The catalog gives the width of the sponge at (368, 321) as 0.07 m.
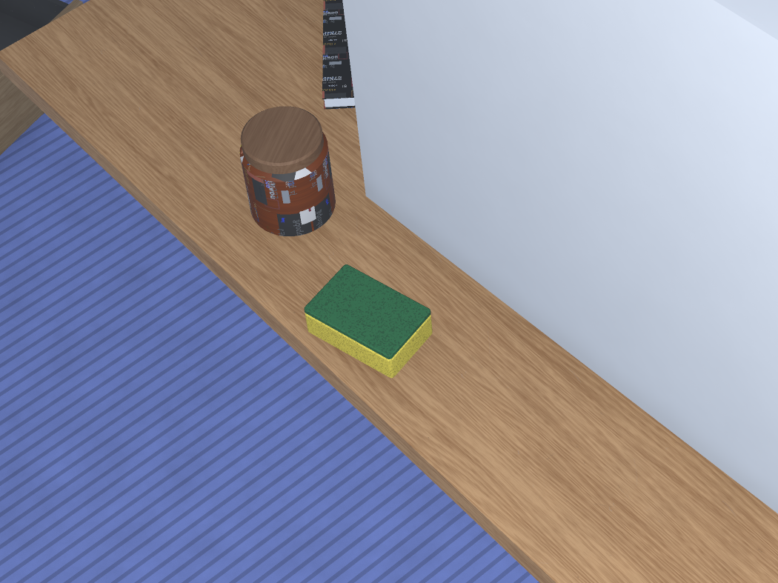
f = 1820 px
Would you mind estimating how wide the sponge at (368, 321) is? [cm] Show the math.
Actual span ≈ 7.0 cm (given)
So the width is 7.0 cm.
